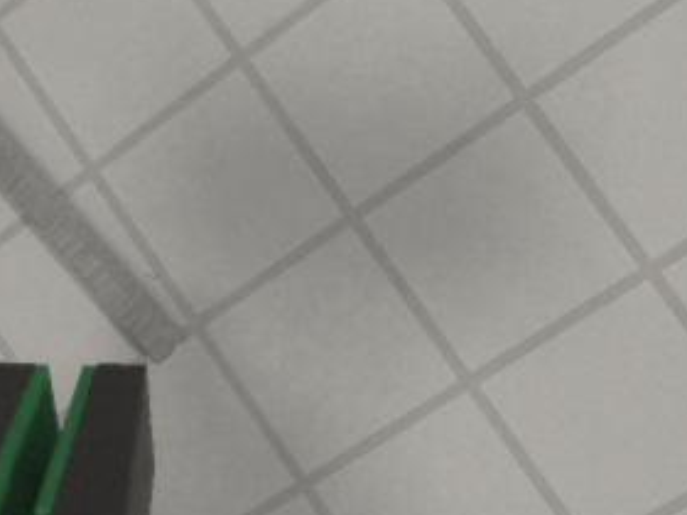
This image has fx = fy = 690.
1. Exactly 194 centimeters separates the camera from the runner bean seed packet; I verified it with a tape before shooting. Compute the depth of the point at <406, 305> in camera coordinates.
Its depth is about 14.3 centimeters.
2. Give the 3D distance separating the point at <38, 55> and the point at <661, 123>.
Around 12.7 centimeters.
